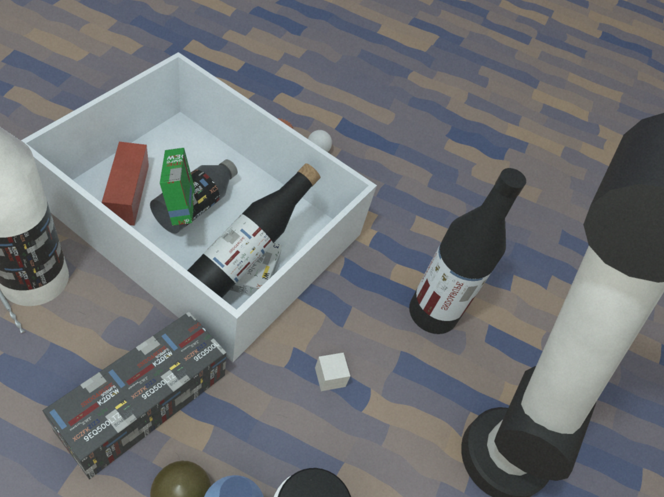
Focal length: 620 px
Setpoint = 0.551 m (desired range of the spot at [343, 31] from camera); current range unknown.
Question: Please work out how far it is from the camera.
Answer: 1.315 m

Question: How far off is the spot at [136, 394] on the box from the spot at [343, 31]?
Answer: 0.904 m

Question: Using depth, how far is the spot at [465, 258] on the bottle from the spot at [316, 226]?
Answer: 0.297 m

